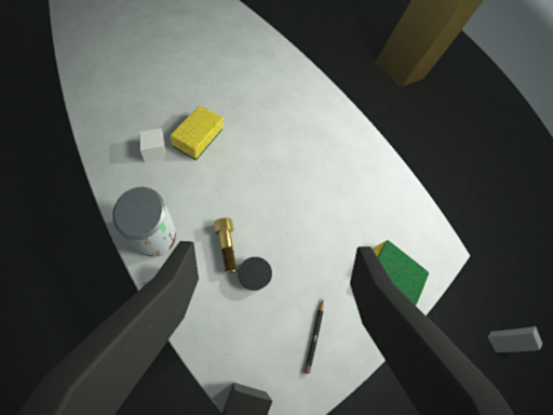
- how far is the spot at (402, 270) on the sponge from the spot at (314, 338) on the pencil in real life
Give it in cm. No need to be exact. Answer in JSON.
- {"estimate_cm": 19}
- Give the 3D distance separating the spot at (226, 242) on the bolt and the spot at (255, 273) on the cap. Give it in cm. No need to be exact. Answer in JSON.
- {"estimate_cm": 7}
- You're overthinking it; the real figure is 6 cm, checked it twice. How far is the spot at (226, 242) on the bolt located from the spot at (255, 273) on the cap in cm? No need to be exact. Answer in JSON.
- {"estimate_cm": 6}
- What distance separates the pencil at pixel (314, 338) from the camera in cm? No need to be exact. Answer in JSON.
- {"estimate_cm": 37}
